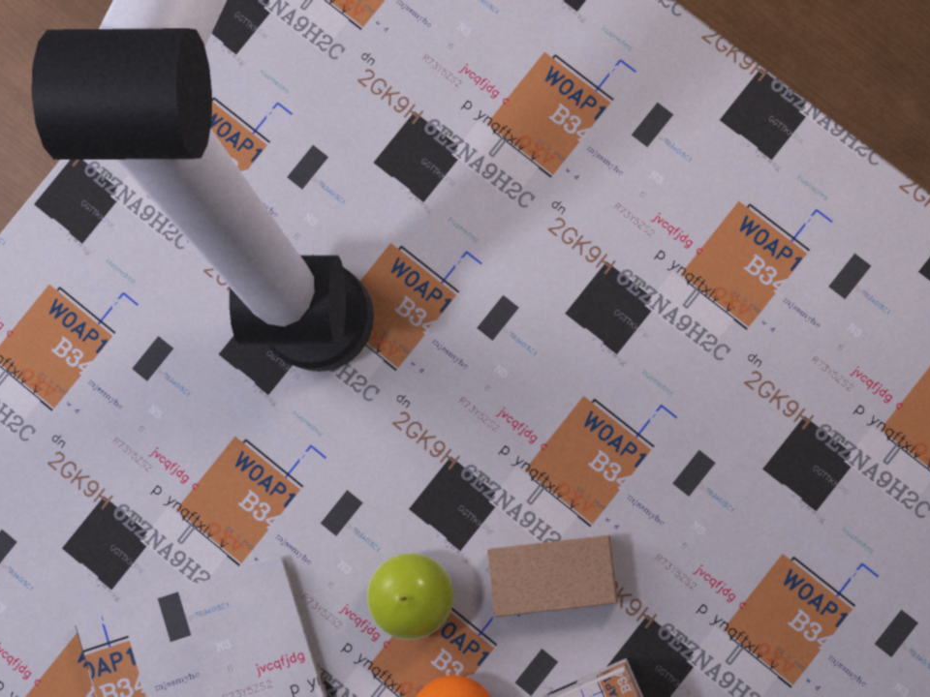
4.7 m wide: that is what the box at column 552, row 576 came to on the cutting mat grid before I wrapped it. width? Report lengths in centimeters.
It looks closer to 4.7cm, so I'd double-check that 4.7 m.
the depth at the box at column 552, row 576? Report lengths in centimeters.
approx. 117.5cm
